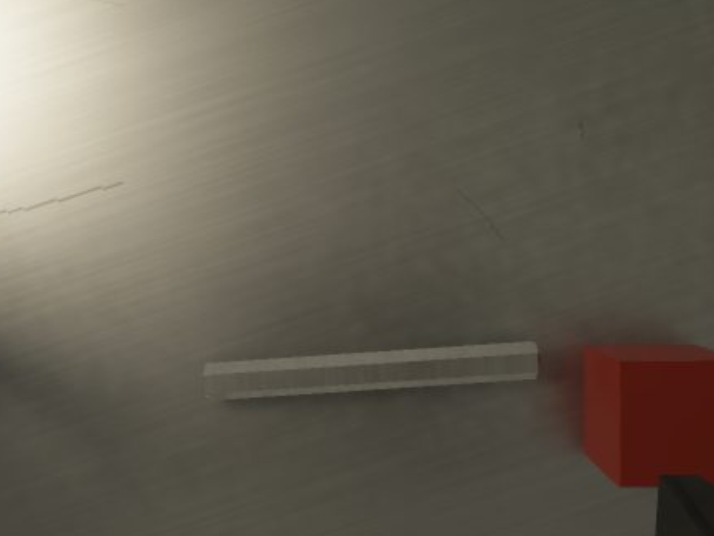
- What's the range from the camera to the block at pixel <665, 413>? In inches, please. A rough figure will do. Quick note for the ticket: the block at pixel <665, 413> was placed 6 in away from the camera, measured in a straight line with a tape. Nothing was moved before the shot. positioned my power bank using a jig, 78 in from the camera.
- The answer is 6 in.
